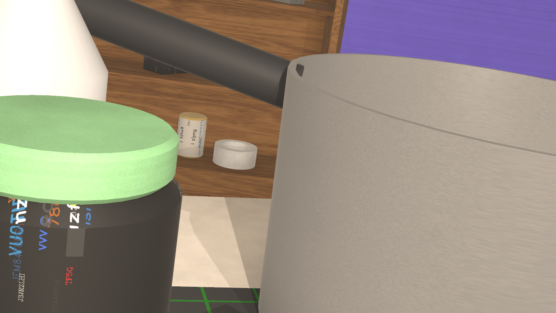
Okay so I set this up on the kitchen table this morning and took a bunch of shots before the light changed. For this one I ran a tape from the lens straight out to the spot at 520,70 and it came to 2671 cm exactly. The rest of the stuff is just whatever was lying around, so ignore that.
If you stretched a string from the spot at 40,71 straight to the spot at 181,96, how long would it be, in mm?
~1850 mm.
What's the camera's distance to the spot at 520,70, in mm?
2671 cm can't be right. It looks like about 2671 mm.
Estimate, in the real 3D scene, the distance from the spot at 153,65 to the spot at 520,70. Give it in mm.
~1369 mm.
